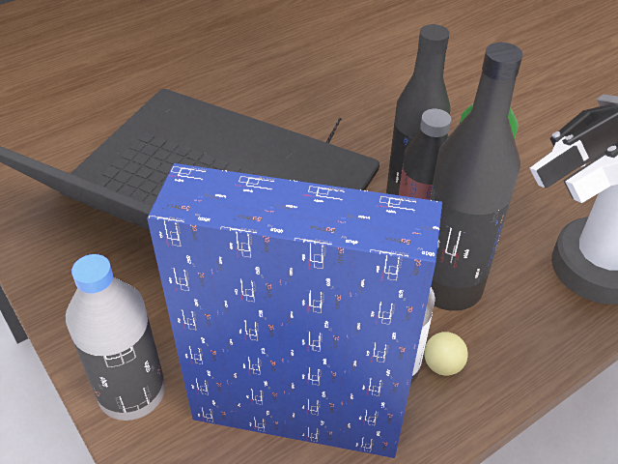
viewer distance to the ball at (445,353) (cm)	70.8
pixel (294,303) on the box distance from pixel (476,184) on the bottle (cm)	22.3
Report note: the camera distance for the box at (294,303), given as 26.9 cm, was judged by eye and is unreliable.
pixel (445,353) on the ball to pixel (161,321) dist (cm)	29.9
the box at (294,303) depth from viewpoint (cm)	53.1
